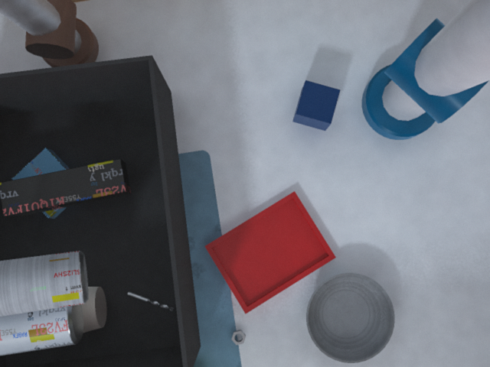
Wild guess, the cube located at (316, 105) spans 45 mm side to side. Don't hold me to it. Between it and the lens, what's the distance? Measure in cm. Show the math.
Actual span ~ 5.5 cm
Endpoints: (299, 100), (334, 110)
Span in the image = sqrt((334 - 299)**2 + (110 - 100)**2) = 36 px
Focal length ~ 510 px
Depth = focal length * actual span / span in the image = 510 * 5.5 / 36 = 77.9 cm
